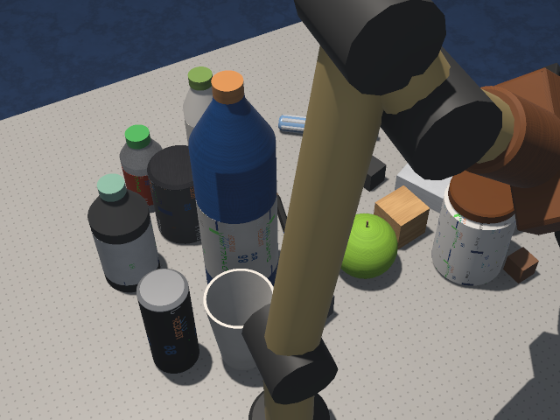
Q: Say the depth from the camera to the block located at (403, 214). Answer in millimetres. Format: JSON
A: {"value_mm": 974}
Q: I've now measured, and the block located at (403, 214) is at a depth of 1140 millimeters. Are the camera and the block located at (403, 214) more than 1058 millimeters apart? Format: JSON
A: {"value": true}
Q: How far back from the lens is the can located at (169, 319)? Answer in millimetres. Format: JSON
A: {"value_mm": 938}
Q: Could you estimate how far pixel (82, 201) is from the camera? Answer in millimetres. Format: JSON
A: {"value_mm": 1237}
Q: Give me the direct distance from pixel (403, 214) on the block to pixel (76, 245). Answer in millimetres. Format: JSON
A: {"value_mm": 484}
